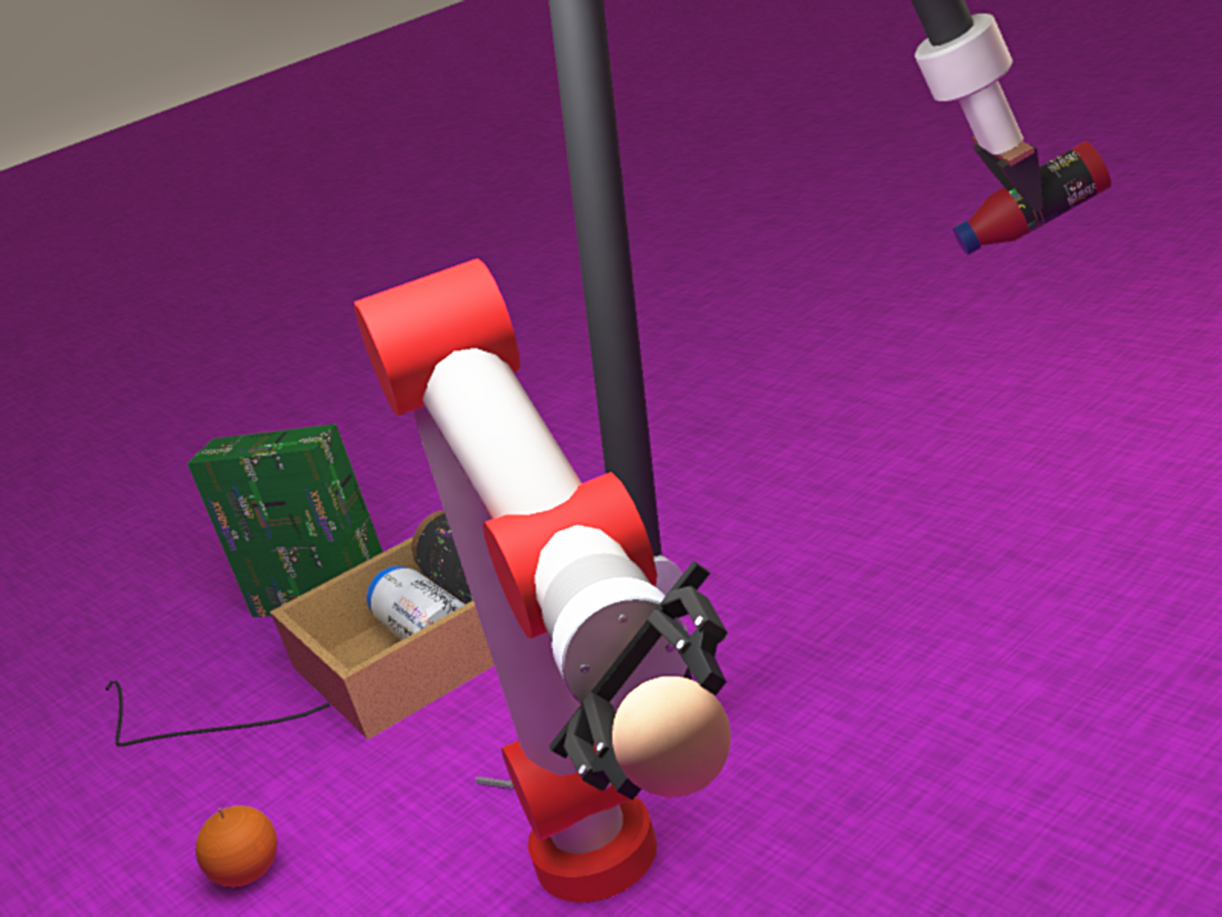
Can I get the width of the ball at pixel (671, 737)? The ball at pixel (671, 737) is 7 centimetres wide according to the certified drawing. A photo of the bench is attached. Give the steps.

True span ≈ 7.0 cm, as given
Answer: 7.0 cm
